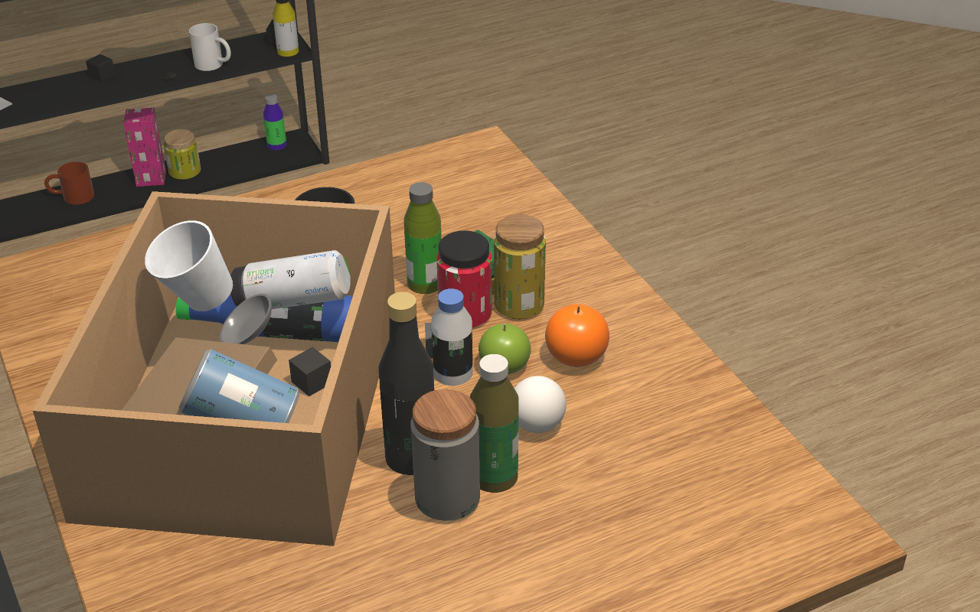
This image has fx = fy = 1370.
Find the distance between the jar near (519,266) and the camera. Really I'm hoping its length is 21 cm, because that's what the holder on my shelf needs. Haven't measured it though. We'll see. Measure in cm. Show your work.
Physical size ≈ 13.6 cm
Edge pixels: (519, 214), (519, 318)
Size in the image = 318 − 214 = 104 px
Depth = focal length × physical size / size in the image = 1370 × 13.6 / 104 = 179.2 cm
